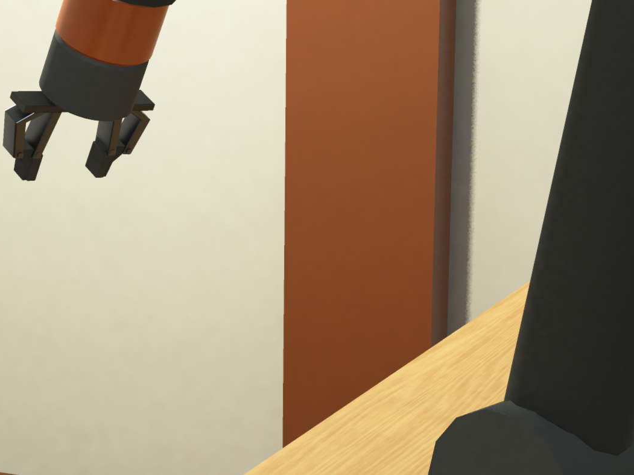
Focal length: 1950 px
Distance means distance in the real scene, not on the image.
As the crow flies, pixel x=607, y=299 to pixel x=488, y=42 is 2591 mm.
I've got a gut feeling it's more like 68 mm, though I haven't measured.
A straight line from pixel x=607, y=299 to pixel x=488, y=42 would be 2591 mm long.
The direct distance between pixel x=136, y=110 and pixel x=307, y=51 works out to 2266 mm.
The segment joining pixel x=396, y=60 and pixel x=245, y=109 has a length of 376 mm.
